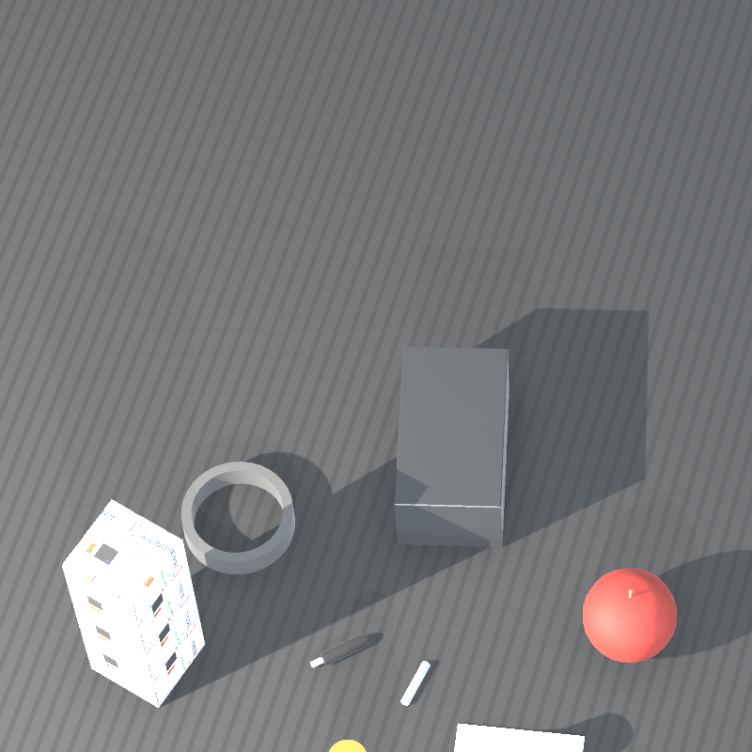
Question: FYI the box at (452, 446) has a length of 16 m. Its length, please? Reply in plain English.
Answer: About 16 cm, going by the photo. Is 16 m a typo?

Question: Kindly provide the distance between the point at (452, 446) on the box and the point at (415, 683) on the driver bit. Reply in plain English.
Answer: It's about 20 cm.

